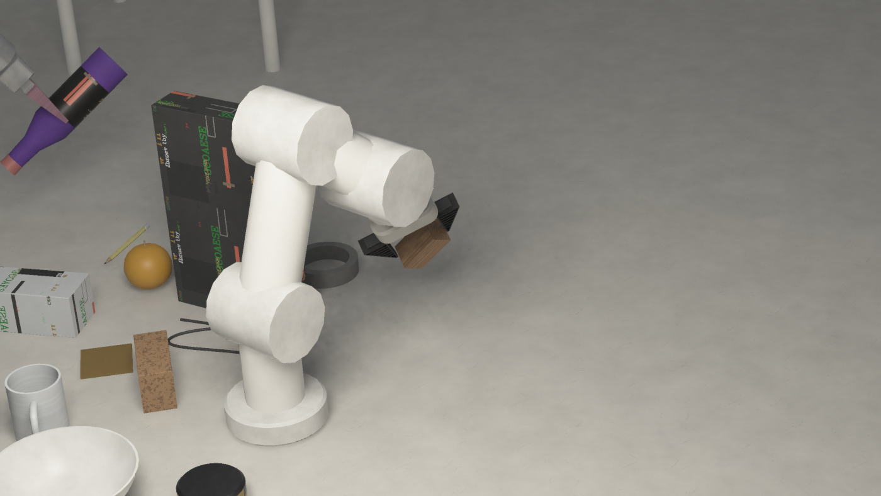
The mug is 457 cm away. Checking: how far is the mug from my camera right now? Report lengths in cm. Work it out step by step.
Depth ≈ 457.0 cm (given)
There's nothing to calculate: the depth is 457.0 cm.
